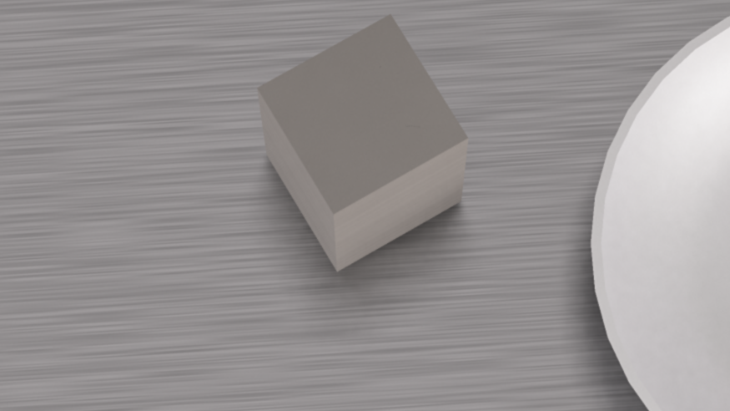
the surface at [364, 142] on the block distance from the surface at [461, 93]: 0.08 meters
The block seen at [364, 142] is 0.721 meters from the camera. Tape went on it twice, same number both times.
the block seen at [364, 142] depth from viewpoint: 0.721 meters
